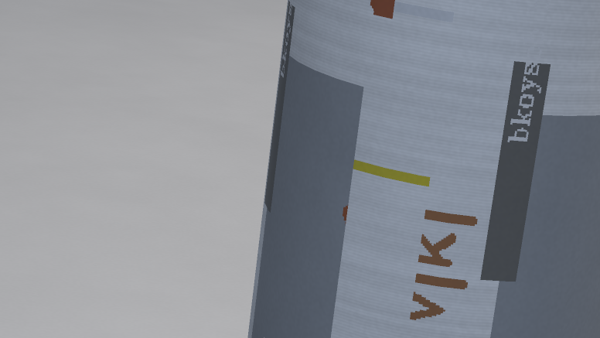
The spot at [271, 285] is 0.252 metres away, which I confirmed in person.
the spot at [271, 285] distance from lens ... 0.252 metres
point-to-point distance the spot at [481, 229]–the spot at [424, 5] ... 0.031 metres
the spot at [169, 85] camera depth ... 0.509 metres
